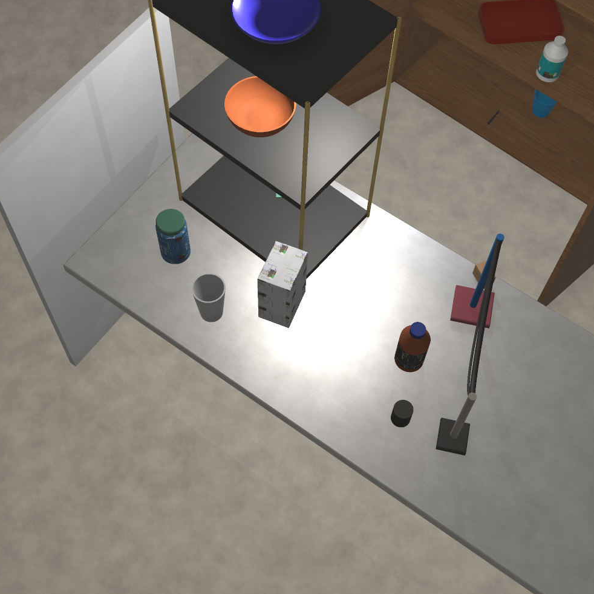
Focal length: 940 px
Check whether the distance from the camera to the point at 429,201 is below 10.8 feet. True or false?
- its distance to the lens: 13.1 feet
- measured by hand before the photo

False.

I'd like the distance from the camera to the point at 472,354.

8 feet.

